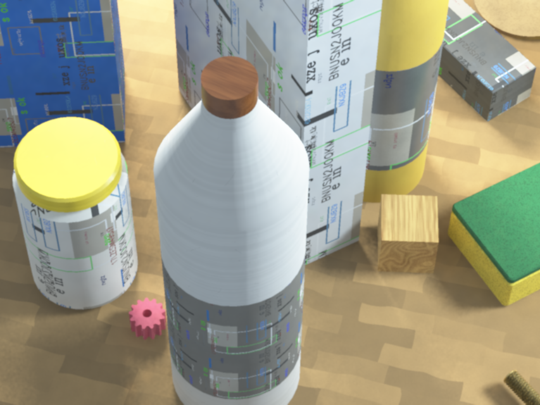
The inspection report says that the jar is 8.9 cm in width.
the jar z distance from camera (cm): 119.3
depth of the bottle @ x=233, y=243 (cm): 102.5
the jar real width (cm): 8.9
